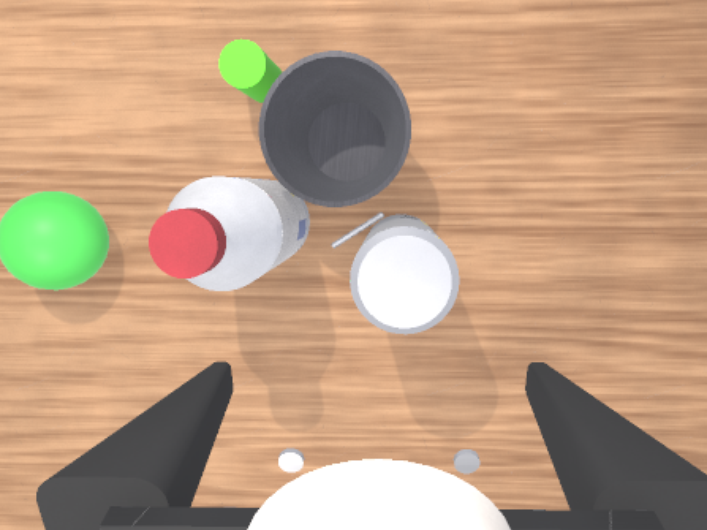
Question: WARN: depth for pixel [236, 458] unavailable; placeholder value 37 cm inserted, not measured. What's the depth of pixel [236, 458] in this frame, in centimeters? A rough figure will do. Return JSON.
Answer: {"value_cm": 43}

